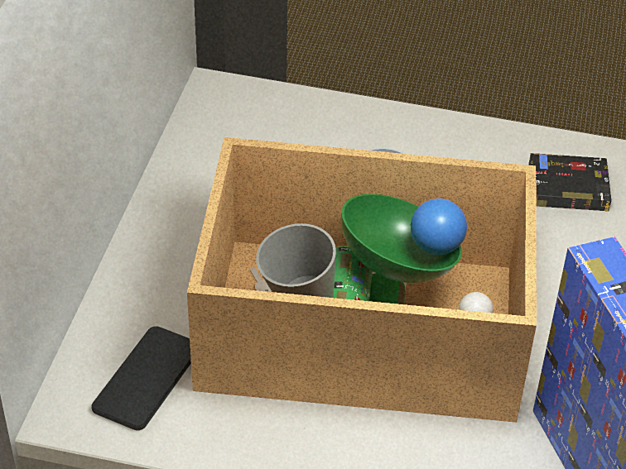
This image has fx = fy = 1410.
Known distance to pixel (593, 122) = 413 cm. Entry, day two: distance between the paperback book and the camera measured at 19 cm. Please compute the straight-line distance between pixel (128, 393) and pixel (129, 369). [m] 0.04 metres
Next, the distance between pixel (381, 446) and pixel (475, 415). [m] 0.14 metres
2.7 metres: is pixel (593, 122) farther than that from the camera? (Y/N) Y
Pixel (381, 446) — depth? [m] 1.94 metres
